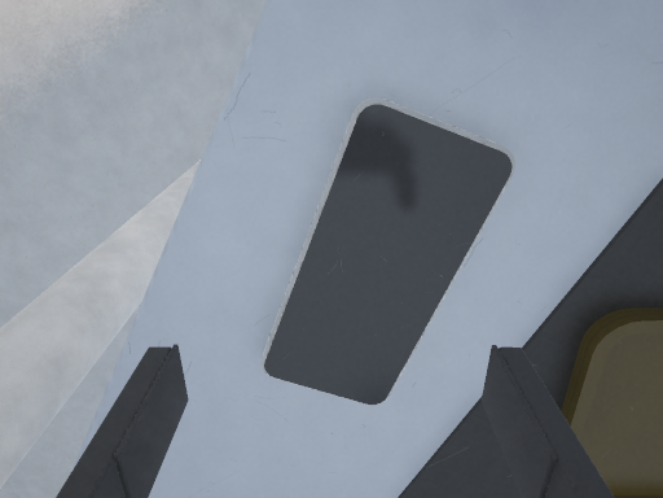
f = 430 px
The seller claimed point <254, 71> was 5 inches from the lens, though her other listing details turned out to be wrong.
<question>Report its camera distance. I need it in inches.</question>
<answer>6.9 inches</answer>
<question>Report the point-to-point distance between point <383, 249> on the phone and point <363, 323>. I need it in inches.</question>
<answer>1.6 inches</answer>
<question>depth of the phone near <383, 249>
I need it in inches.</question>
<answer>7.9 inches</answer>
